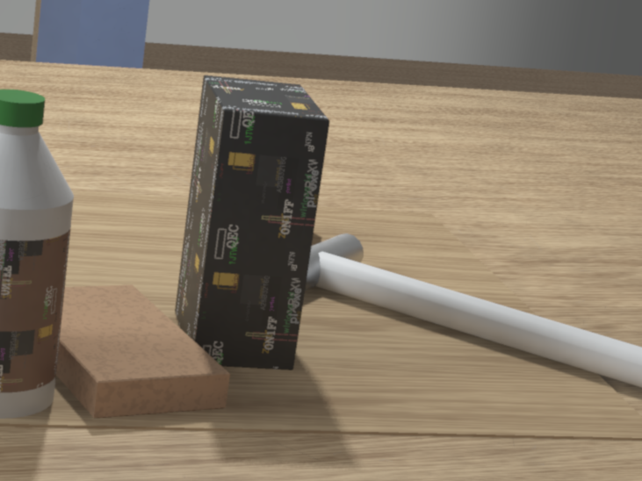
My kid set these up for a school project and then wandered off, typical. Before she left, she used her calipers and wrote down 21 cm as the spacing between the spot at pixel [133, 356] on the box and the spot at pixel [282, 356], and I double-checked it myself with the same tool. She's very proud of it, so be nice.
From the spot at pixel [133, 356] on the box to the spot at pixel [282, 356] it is 21 cm.
